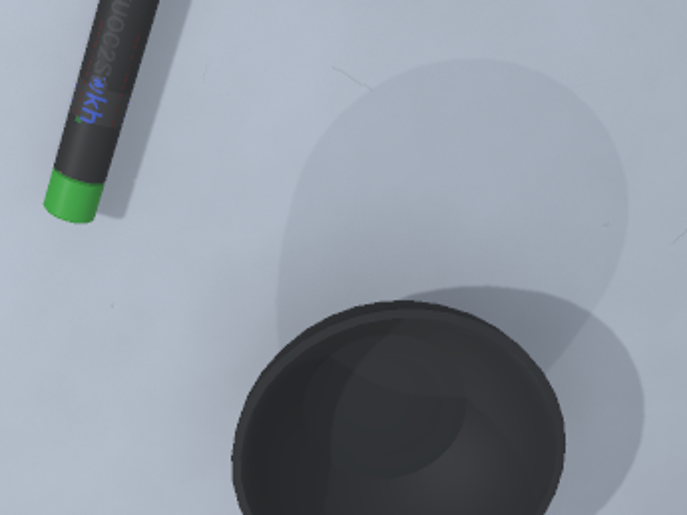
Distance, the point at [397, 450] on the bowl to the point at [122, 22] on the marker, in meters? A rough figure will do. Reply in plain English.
As the crow flies, the point at [397, 450] on the bowl to the point at [122, 22] on the marker is 0.18 m.
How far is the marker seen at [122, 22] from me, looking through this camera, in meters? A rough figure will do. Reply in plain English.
The marker seen at [122, 22] is at a depth of 0.32 m.
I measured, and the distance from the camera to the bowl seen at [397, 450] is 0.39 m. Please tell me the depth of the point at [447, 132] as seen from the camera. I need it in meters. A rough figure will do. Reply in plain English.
The scene depth at the point at [447, 132] is 0.35 m.
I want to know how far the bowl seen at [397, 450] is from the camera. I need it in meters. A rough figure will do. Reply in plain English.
The distance between the lens and the bowl seen at [397, 450] is 0.39 m.
